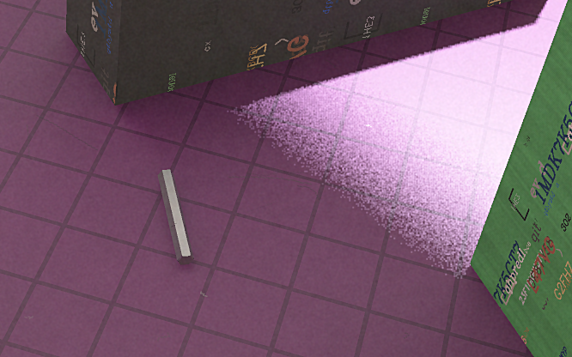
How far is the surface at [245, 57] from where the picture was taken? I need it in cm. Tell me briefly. About 42.4cm.
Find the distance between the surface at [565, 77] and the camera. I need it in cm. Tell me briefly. About 32cm from the camera.
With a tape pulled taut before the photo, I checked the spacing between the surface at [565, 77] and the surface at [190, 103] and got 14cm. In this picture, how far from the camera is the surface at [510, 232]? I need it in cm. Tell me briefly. The depth is 36.2cm.
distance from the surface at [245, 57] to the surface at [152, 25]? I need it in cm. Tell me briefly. It comes to 4.4cm.
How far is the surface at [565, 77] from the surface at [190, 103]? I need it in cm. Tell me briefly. I get 14cm.
